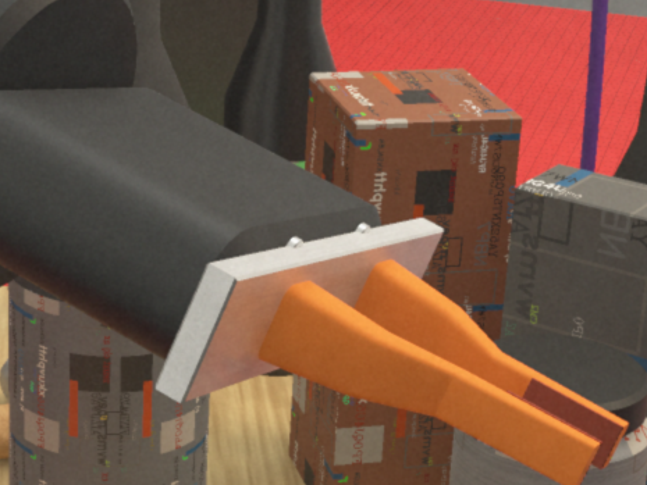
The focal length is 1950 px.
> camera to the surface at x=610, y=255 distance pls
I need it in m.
0.733 m or so.
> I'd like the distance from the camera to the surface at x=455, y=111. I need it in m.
0.799 m or so.
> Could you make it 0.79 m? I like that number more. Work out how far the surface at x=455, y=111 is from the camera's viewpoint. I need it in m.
That's 0.799 m.
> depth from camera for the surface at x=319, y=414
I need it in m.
The surface at x=319, y=414 sits about 0.853 m away.
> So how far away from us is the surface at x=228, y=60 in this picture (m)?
About 1.042 m.
